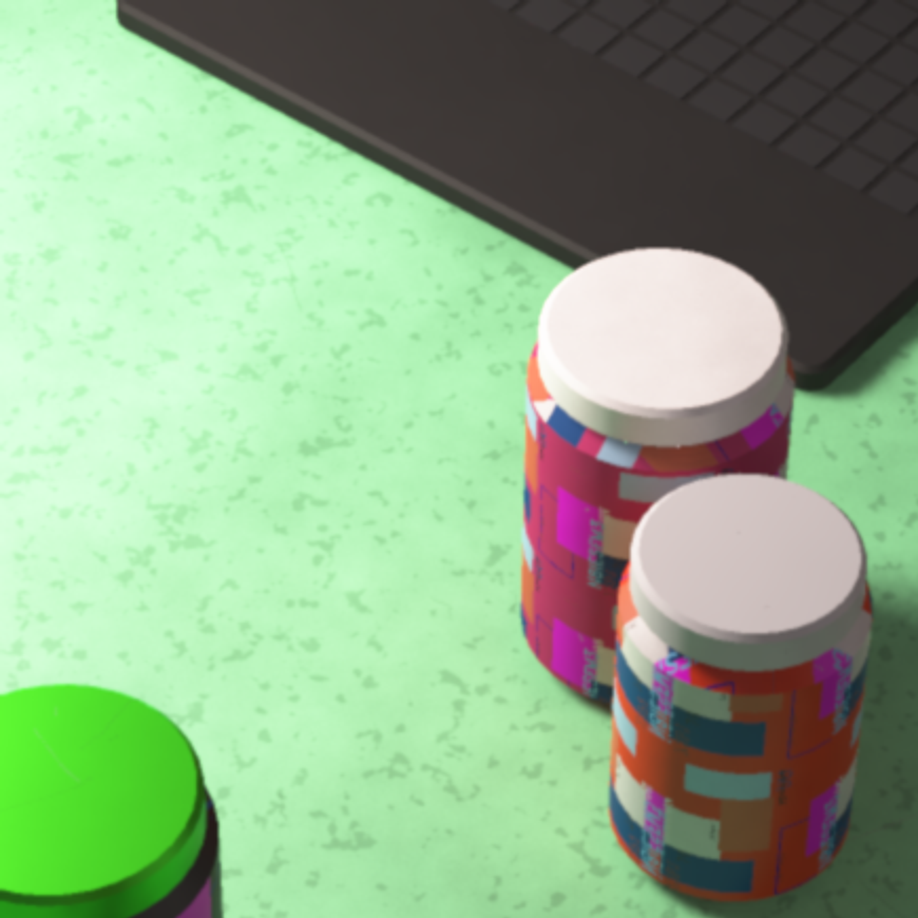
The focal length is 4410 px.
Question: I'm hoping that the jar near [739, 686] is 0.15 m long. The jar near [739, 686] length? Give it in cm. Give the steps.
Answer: Depth: about 126.3 cm
Opposite edges: (728, 900), (753, 475)
Apparent size = sqrt((753 - 728)^2 + (900 - 475)^2) = 426 px
Actual size = depth * apparent size / focal length = 126.3 * 426 / 4410 = 12.2 cm
